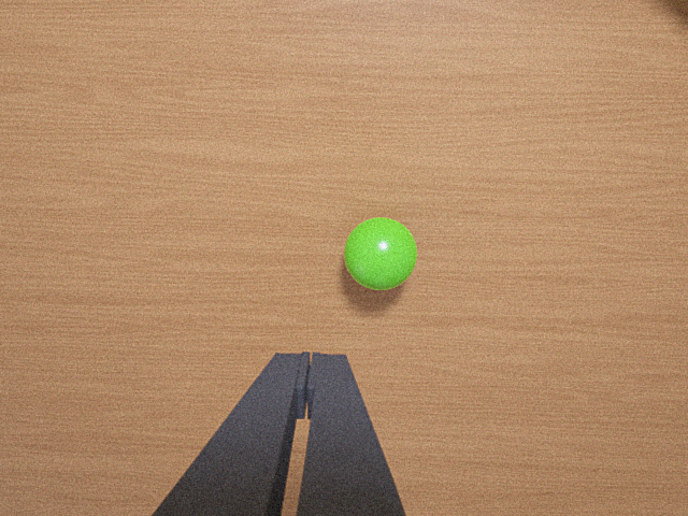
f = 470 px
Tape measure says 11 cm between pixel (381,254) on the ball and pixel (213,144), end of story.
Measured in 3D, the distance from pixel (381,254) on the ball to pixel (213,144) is 11 cm.
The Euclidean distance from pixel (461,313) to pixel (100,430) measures 26 cm.
